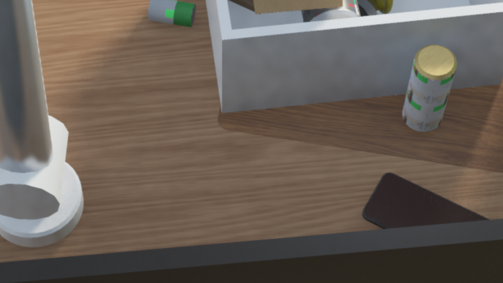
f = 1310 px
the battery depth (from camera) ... 5.9 ft.
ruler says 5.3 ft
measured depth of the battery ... 5.3 ft.
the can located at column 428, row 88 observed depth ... 4.8 ft.
